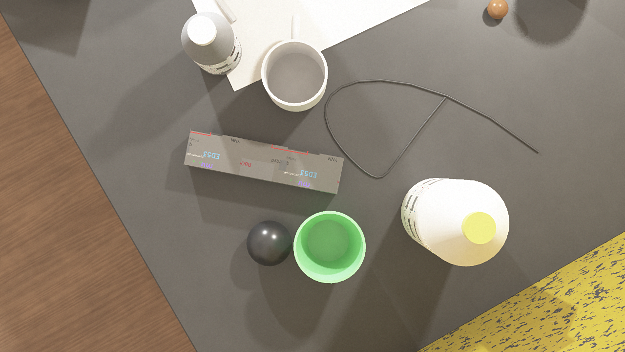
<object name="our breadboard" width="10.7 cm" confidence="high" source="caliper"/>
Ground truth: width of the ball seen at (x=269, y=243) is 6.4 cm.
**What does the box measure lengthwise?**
22.1 cm.

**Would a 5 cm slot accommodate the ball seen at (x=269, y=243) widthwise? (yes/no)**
No.

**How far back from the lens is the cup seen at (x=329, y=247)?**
134.9 cm.

